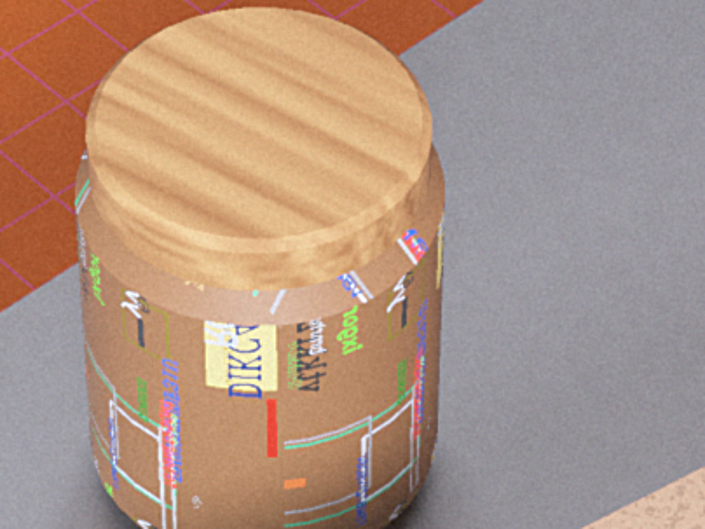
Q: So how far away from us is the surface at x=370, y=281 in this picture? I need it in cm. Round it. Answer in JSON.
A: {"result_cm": 80}
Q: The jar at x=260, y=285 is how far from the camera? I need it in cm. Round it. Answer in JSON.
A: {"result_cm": 79}
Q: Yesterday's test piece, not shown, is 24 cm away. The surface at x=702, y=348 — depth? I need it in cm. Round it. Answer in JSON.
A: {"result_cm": 90}
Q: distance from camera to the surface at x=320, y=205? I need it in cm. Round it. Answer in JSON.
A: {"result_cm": 79}
